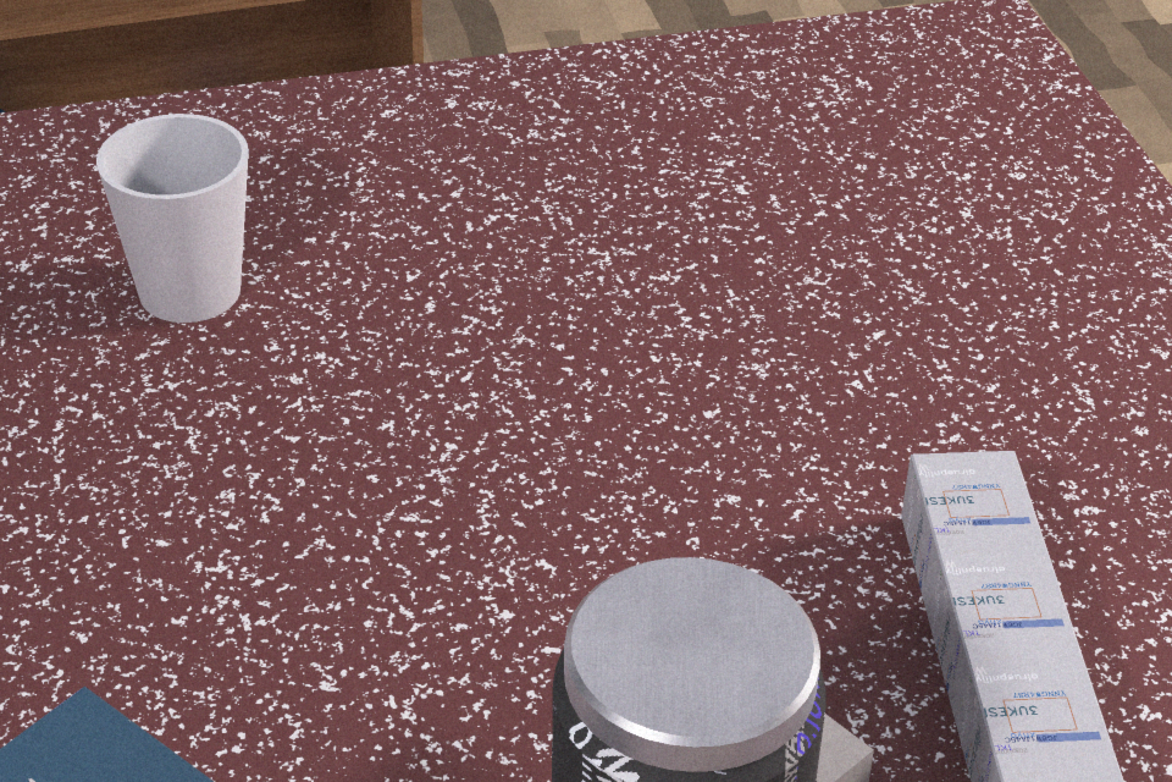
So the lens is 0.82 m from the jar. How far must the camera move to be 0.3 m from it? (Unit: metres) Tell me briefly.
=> Going by the figure you gave, it's 0.52 m.
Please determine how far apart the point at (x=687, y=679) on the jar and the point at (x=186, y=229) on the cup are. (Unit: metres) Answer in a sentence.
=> A straight line from the point at (x=687, y=679) on the jar to the point at (x=186, y=229) on the cup would be 0.535 m long.
